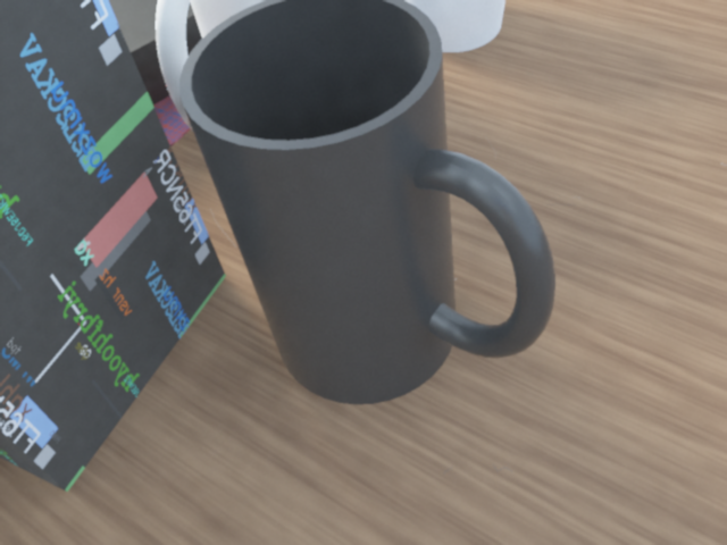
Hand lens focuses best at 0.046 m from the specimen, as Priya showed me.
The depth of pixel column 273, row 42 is 0.209 m.
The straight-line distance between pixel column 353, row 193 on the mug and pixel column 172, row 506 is 0.125 m.
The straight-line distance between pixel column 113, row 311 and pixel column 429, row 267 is 0.103 m.
